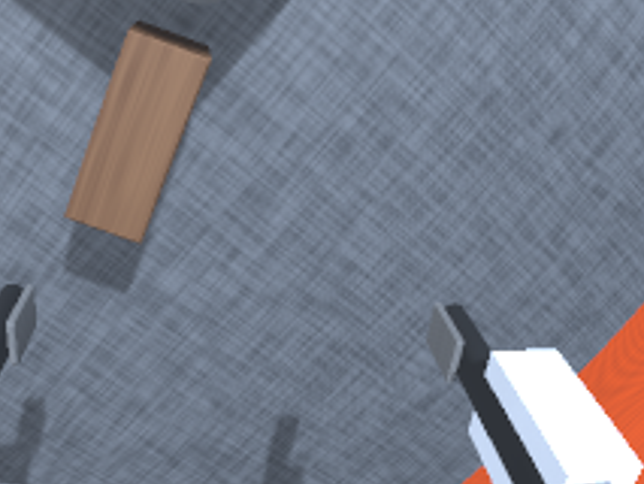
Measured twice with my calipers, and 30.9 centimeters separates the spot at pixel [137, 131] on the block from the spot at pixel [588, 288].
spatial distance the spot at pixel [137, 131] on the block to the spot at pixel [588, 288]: 30.9 centimeters.
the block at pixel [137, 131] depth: 27.9 centimeters.
